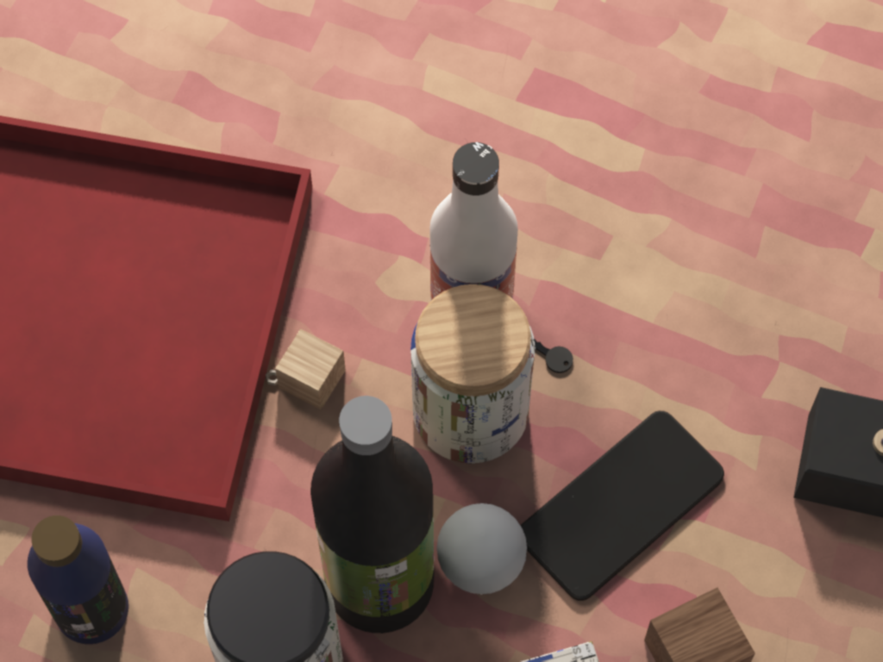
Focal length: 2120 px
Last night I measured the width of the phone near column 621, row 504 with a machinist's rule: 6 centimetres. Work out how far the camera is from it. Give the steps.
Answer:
Real size = 6.0 cm (your figure)
Opposite edges: (589, 467), (653, 541)
Size in pixels = √((653 - 589)² + (541 - 467)²) = 98 px
Distance from the camera = focal length · real size / size in pixels = 2120 · 6.0 / 98 = 129.8 cm
